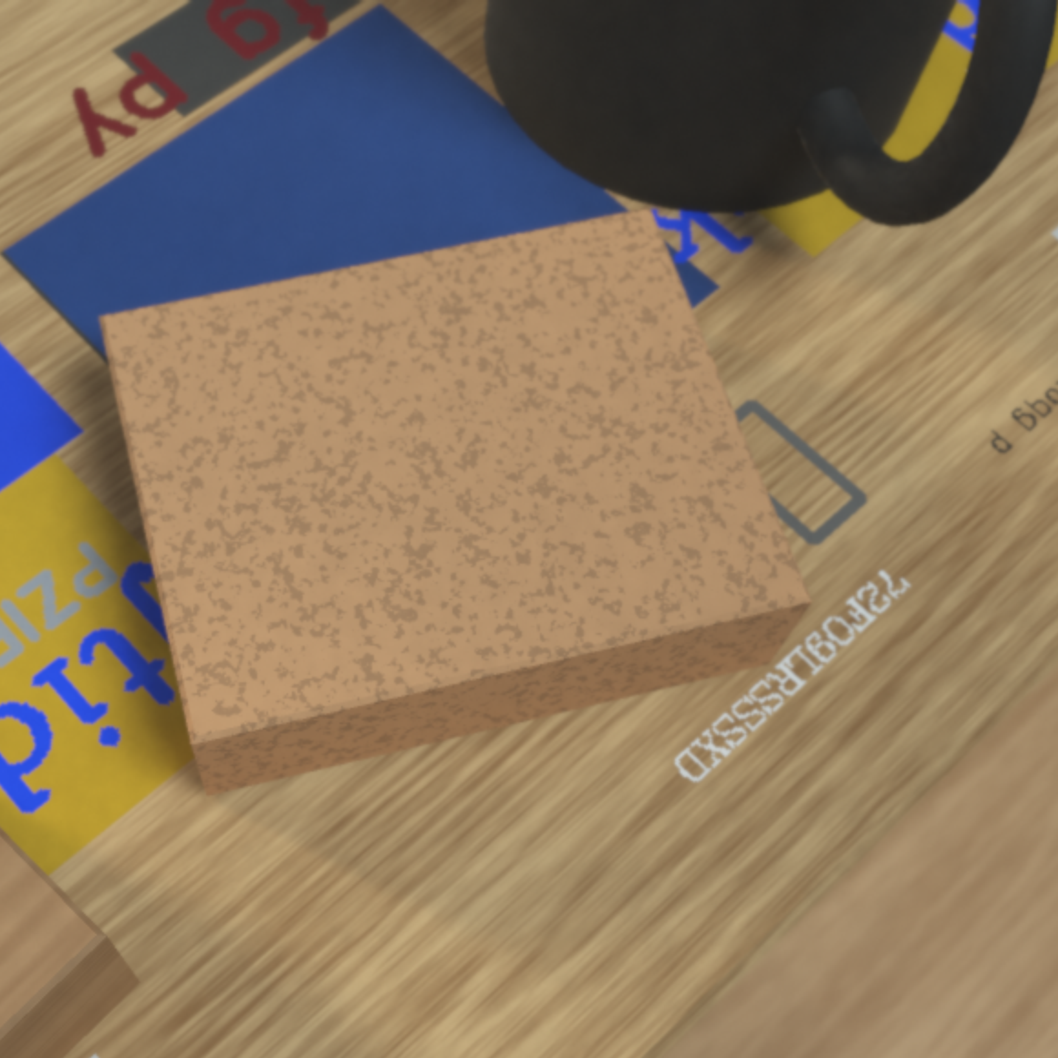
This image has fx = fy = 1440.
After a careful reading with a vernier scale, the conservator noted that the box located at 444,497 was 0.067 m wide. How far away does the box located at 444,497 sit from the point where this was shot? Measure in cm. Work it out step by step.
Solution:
Actual size ≈ 6.7 cm, as given
Opposite edges: (152, 556), (740, 429)
Size in pixels = sqrt((740 - 152)^2 + (556 - 429)^2) = 602 px
Distance = focal length * actual size / size in pixels = 1440 * 6.7 / 602 = 16.0 cm
